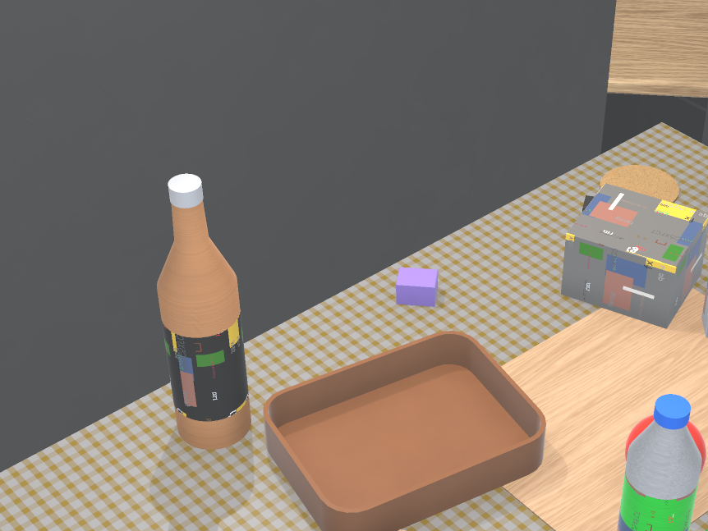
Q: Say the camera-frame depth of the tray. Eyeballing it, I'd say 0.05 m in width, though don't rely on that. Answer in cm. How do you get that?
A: True span ≈ 25.3 cm
Edge pixels: (288, 482), (517, 384)
Span in pixels = √((517 − 288)² + (482 − 384)²) = 249 px
Focal length ≈ 1420 px
Depth = focal length × true span ÷ span in pixels = 1420 × 25.3 ÷ 249 = 144.3 cm
